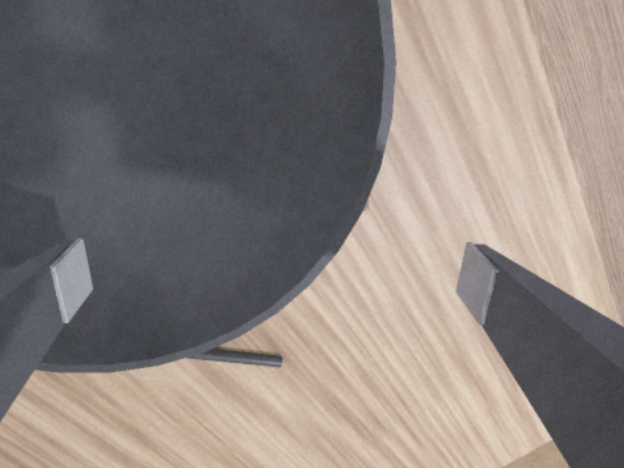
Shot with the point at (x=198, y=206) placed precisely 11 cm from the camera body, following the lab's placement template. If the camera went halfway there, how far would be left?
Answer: 5.5 cm
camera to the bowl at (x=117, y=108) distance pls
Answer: 9.6 cm
